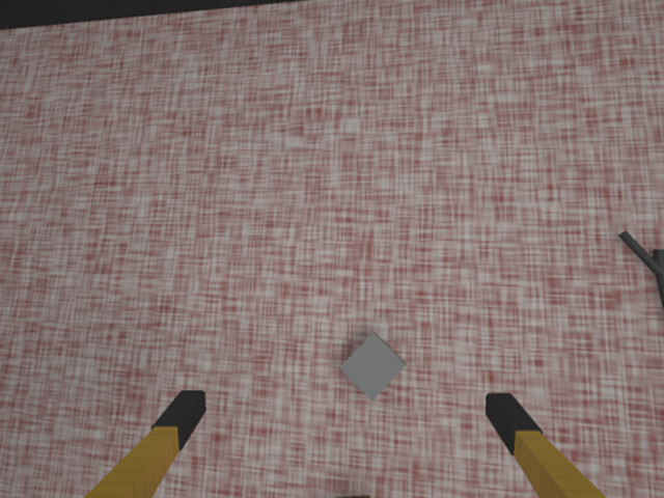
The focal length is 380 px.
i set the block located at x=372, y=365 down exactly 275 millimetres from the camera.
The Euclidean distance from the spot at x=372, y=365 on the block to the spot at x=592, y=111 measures 264 millimetres.
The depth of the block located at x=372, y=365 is 275 millimetres.
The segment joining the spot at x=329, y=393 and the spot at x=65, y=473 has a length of 236 millimetres.
